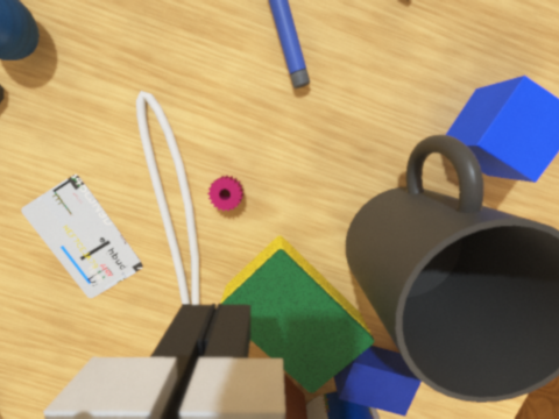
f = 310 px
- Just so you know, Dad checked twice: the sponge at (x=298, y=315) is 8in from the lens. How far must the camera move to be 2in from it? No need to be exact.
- That comes to 6in.
